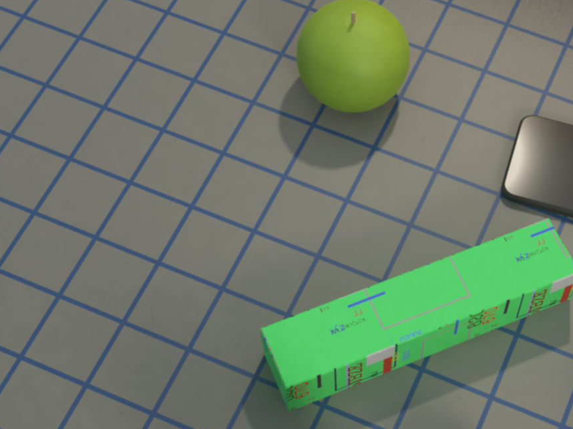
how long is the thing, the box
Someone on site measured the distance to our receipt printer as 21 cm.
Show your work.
Depth ~ 72.1 cm
Edges: (272, 371), (567, 252)
Span in pixels = sqrt((567 - 272)**2 + (371 - 252)**2) = 318 px
Focal length ~ 1180 px
True span = depth * span in pixels / focal length = 72.1 * 318 / 1180 = 19.4 cm
